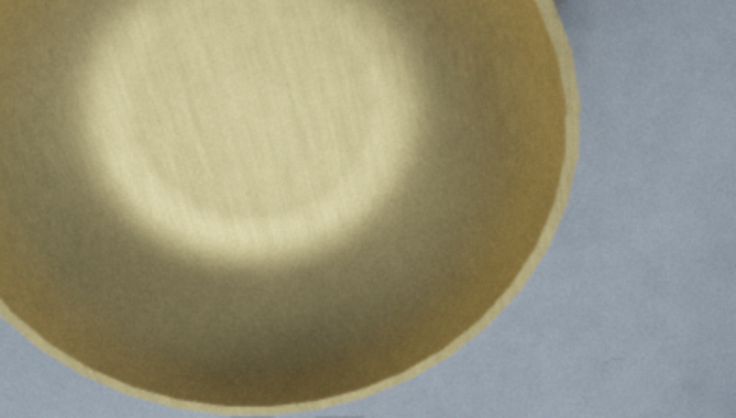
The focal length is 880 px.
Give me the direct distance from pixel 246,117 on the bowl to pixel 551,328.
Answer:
115 millimeters
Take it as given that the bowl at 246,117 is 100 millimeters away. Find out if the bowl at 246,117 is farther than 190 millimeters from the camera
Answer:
no
